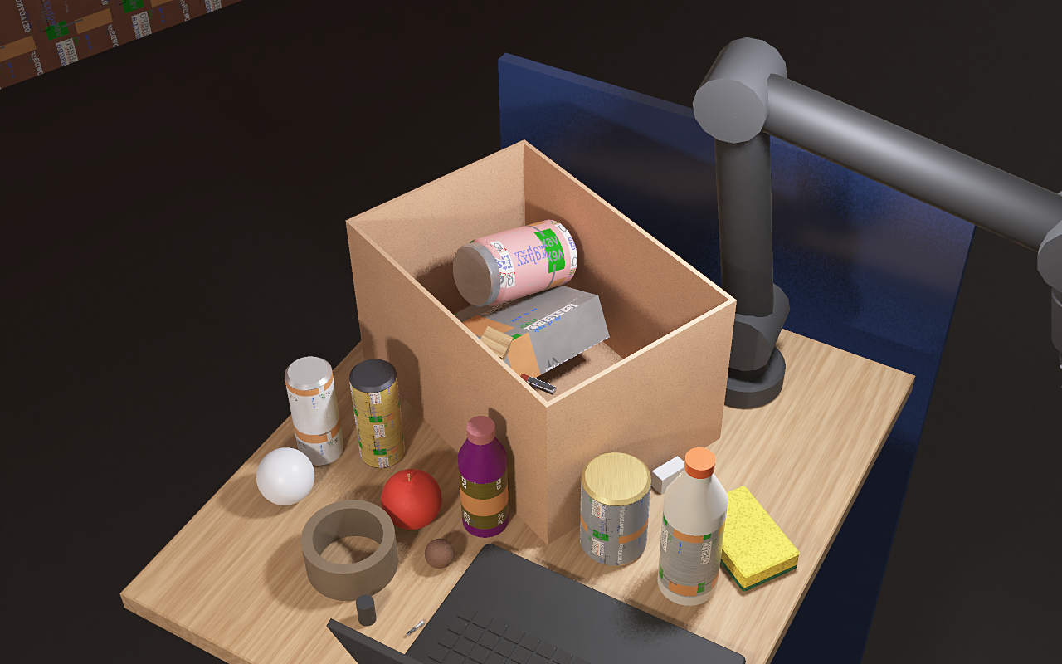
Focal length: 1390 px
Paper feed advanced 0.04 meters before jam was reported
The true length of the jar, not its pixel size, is 0.15 meters.
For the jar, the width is 0.08 meters.
